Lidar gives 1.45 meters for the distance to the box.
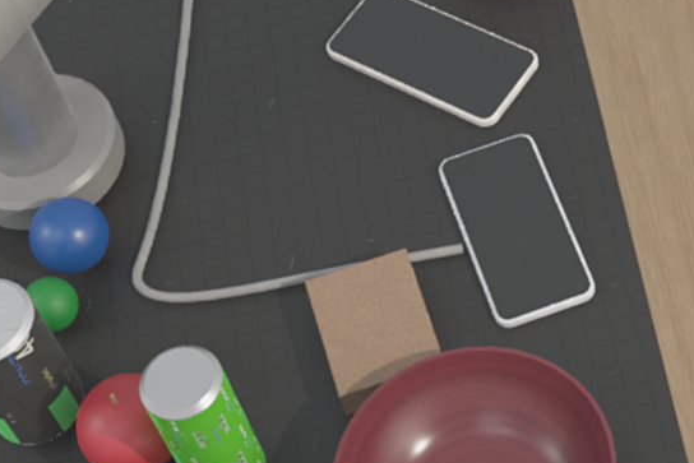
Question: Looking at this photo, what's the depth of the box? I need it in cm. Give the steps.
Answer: Distance ≈ 145.0 cm (given)
No estimate is needed, so the answer is 145.0 cm.
